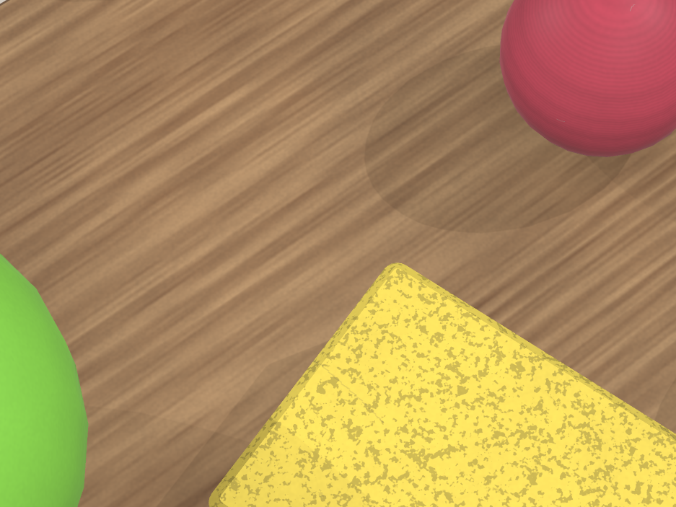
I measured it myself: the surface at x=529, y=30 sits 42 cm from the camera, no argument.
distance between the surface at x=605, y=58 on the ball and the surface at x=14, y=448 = 17 cm
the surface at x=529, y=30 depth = 42 cm
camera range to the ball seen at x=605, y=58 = 41 cm
